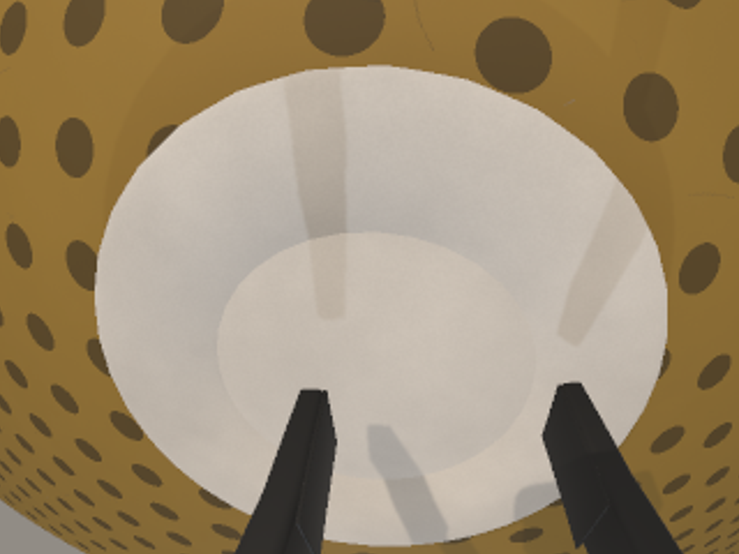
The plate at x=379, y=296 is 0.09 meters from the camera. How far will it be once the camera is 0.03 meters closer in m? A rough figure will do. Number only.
0.06
